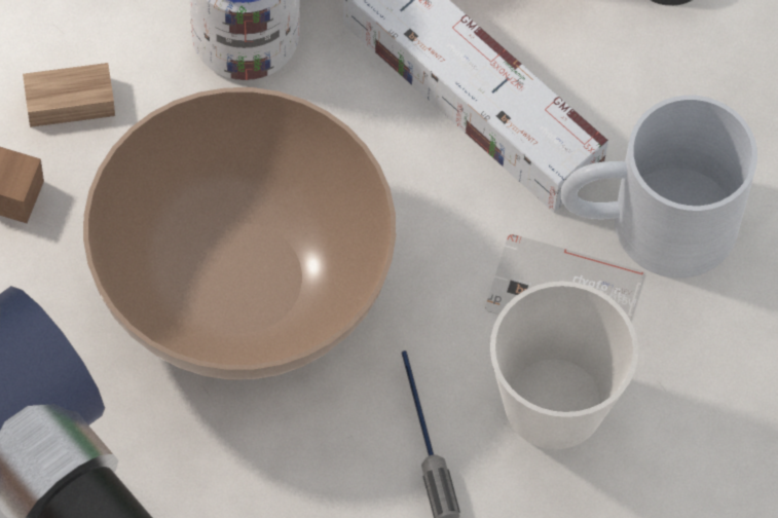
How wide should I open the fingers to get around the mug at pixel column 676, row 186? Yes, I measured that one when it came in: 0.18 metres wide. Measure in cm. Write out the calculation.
Real size = 18.0 cm (as stated)
There's nothing to calculate: the width is 18.0 cm.
